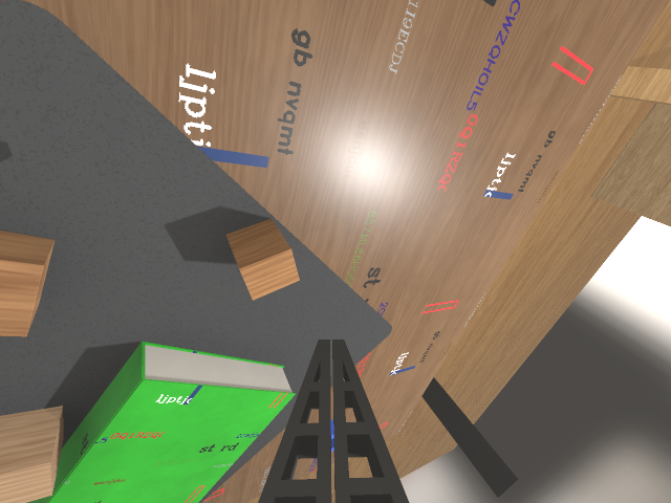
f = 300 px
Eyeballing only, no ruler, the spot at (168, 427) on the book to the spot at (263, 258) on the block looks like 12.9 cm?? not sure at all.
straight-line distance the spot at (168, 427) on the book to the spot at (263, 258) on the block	16.1 cm.
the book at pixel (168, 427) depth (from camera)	22.9 cm.
